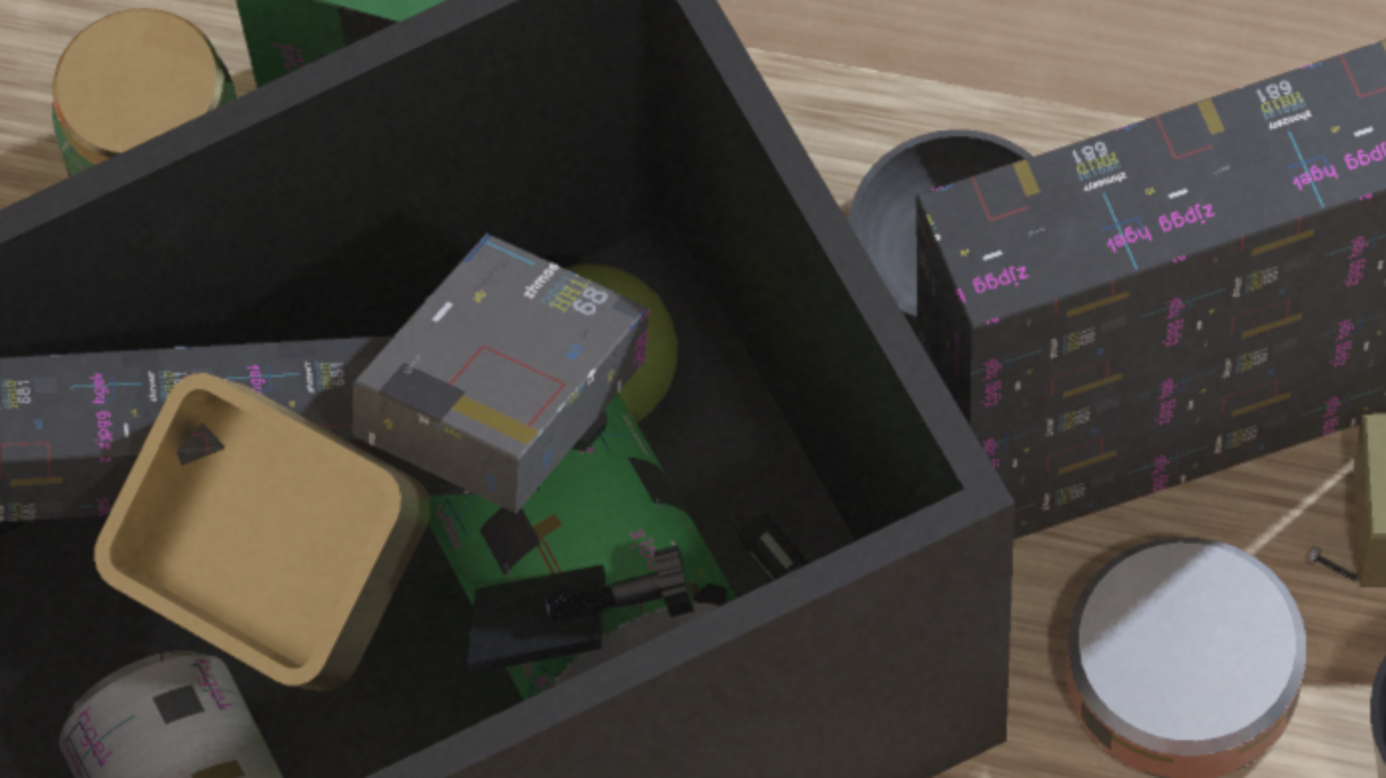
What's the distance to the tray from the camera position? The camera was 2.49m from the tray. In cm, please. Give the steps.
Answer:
Distance = 249.0 cm, as given
No estimate is needed, so the answer is 249.0 cm.
